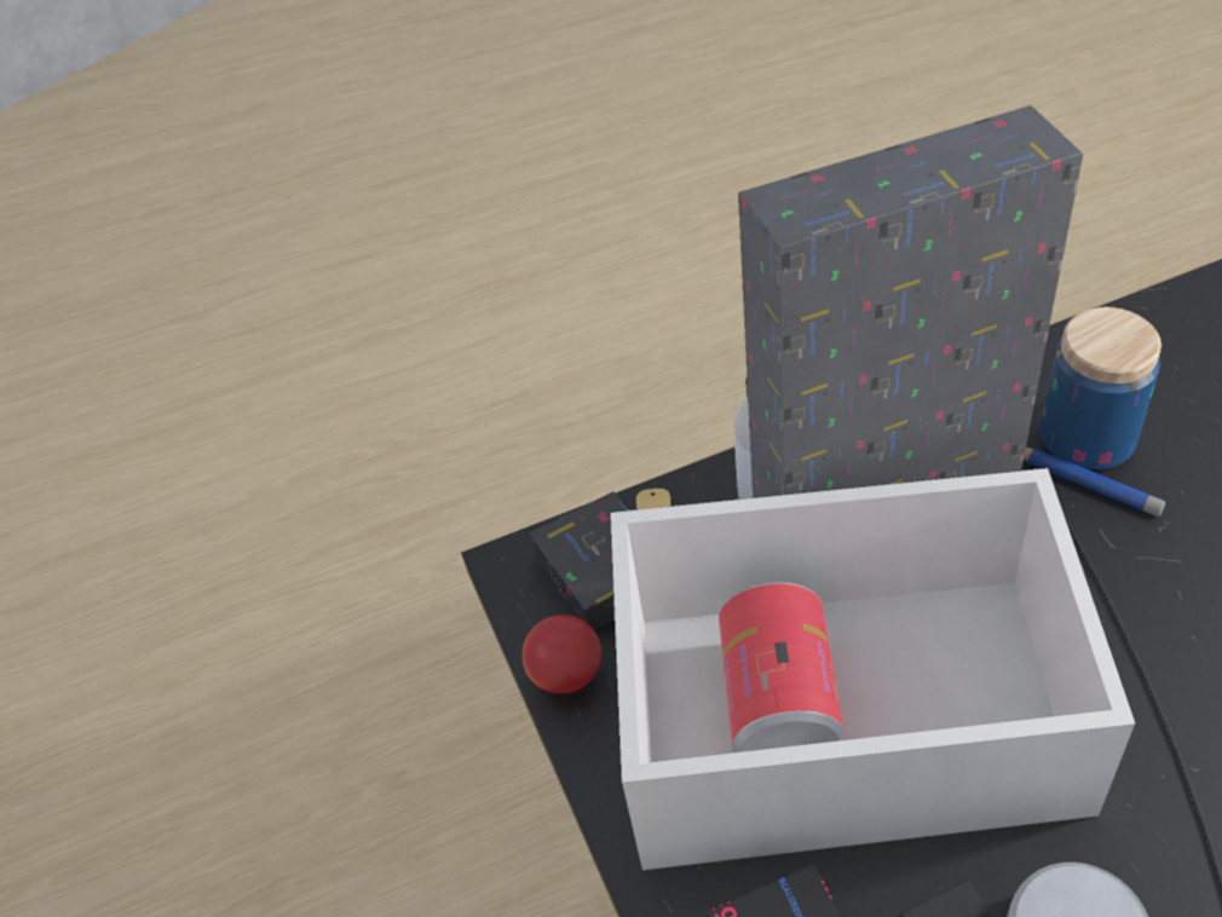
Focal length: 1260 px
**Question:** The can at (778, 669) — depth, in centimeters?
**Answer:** 81.8 centimetres.

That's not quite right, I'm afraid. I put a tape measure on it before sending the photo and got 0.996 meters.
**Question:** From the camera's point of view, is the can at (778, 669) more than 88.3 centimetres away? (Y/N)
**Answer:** Y.

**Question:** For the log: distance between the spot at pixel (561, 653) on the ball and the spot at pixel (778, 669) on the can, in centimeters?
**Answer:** 18.7 centimetres.

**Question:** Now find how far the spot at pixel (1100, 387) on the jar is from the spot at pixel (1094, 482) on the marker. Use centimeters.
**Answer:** 10.6 centimetres.

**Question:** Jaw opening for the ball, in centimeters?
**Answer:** 6.4 centimetres.

